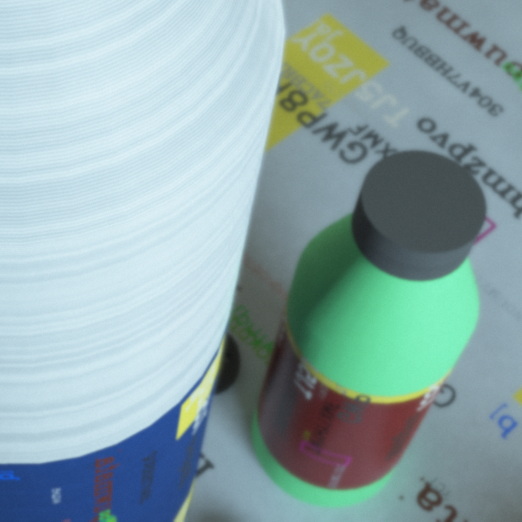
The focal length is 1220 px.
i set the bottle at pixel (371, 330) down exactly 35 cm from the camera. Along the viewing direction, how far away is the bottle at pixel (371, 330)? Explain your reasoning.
Distance: about 35.0 cm (from the question)
So the depth is 35.0 cm.
